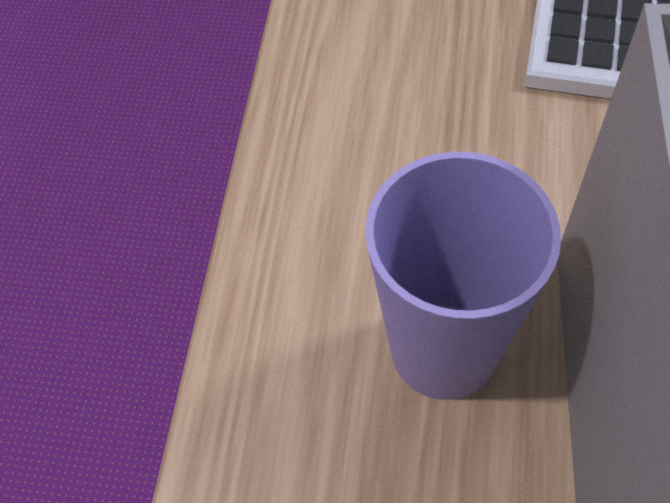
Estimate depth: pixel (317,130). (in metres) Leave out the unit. 0.489
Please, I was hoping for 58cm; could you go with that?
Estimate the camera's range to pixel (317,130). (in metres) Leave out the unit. 0.489
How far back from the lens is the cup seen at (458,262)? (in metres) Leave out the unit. 0.397
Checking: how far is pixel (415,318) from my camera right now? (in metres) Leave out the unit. 0.322
